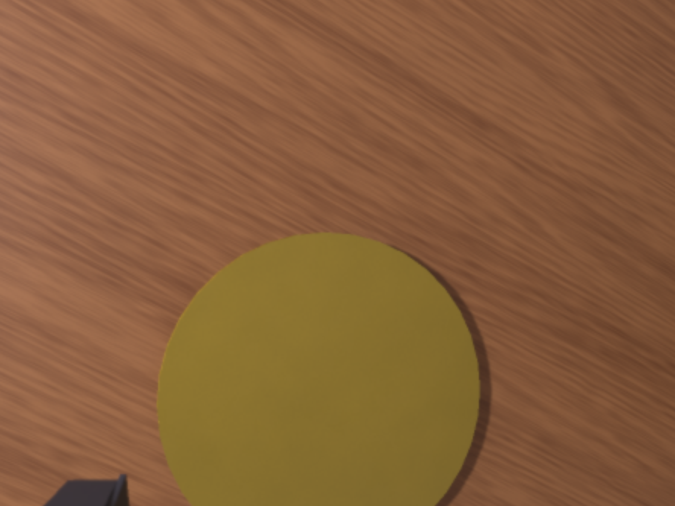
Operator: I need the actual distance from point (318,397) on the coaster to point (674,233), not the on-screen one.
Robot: 124mm
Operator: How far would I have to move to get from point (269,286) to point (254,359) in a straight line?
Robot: 20mm
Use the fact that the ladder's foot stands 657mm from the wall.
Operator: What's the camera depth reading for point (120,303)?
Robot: 226mm
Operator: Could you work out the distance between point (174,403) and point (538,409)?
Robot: 108mm
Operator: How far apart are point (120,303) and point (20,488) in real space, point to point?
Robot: 53mm
